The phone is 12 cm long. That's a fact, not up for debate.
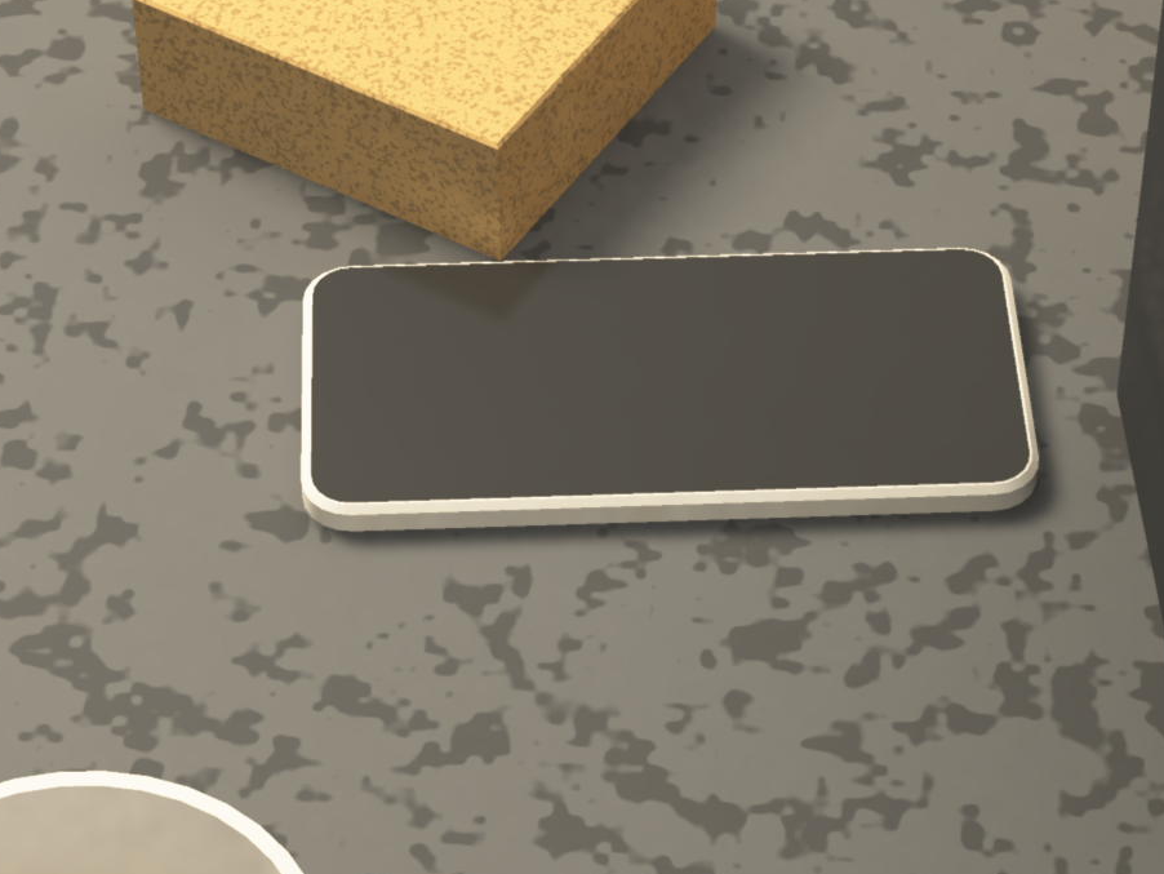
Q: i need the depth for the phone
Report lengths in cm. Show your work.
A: True size = 12.0 cm (your figure)
Opposite edges: (302, 400), (1025, 377)
Size in the image = √((1025 − 302)² + (400 − 377)²) = 723 px
Focal length ≈ 4310 px
Distance = focal length × true size ÷ size in the image = 4310 × 12.0 ÷ 723 = 71.5 cm
